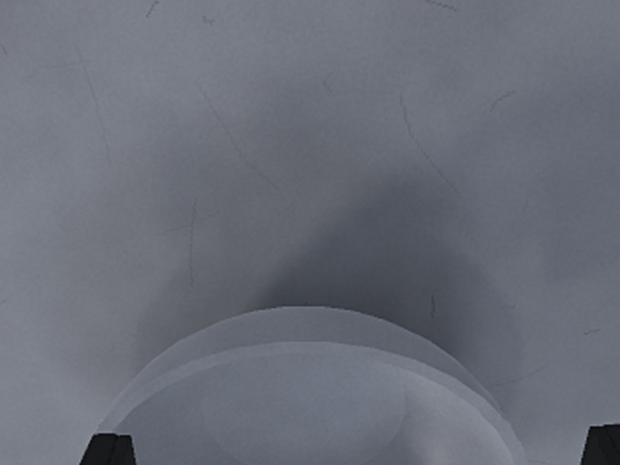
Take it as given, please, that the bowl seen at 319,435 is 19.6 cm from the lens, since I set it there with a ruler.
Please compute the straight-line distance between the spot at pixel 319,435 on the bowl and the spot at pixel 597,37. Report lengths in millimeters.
I get 126 mm.
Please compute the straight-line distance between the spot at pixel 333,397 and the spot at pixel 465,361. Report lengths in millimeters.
Straight line: 38 mm.
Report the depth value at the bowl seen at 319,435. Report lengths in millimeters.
The camera is 196 mm from the bowl seen at 319,435.
